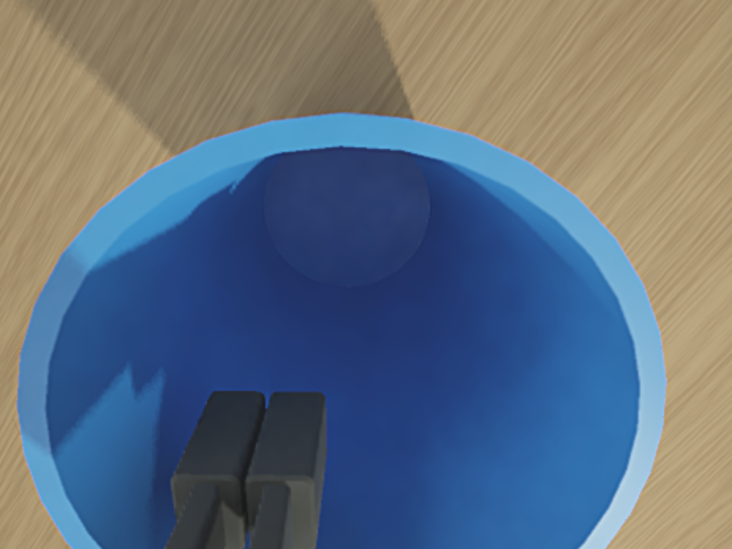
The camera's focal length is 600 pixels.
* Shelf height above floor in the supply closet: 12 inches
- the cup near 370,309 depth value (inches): 6
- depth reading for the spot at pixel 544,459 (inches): 4
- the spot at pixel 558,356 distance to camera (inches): 4
